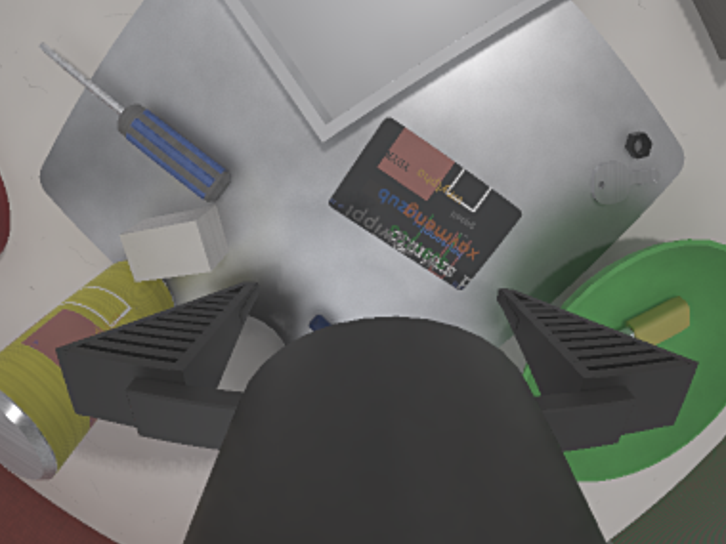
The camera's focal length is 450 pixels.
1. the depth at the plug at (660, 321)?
Maybe 8.7 inches.
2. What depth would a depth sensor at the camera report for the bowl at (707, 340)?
Depth: 9 inches.
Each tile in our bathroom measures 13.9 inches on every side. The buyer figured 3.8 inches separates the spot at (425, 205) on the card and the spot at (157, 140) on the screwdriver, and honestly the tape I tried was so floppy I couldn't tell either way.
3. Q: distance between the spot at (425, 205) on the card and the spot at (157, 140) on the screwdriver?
Roughly 5.4 inches in a straight line.
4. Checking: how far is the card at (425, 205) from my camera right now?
8.6 inches.
